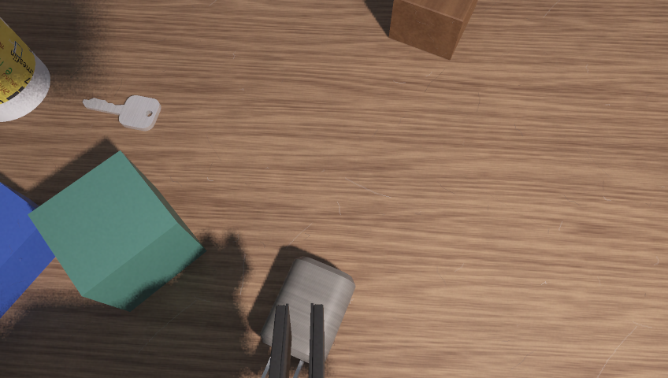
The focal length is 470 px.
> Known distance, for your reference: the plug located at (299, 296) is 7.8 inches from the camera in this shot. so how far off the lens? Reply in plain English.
The camera is separated from the plug located at (299, 296) by 7.8 inches.
